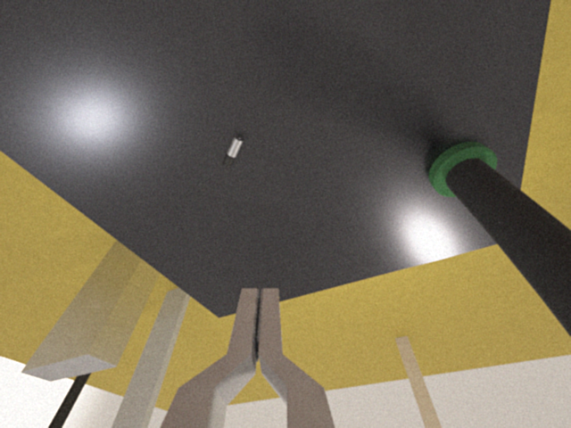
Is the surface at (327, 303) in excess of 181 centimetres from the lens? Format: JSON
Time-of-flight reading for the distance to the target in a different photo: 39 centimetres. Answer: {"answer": true}
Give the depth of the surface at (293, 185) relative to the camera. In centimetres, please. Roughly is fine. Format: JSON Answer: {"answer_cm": 42}
